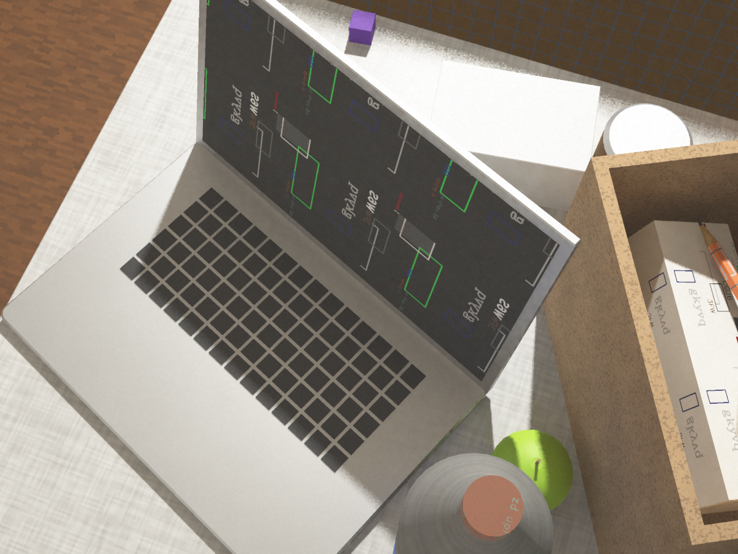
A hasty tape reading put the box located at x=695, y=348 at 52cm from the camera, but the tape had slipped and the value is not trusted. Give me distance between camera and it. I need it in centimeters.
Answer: 67cm
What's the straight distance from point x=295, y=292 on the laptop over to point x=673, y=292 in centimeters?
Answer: 32.4cm
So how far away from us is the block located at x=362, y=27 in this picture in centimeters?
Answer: 94.6cm
